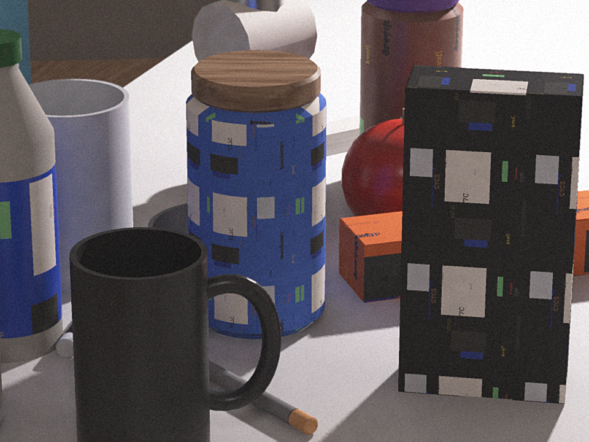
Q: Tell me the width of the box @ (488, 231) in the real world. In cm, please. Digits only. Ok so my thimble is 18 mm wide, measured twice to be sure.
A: 9
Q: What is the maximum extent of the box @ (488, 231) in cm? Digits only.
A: 17.7
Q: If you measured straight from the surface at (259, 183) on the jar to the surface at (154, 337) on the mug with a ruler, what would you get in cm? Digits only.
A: 16.9
